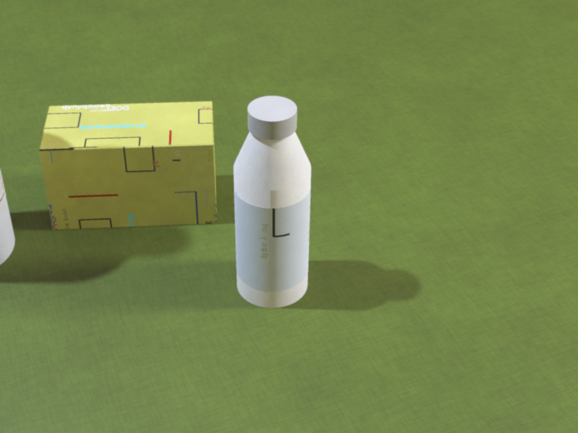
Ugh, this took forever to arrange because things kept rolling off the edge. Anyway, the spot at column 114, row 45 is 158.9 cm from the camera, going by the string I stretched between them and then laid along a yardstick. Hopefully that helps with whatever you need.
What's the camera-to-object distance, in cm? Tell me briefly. 158.9 cm from the camera.
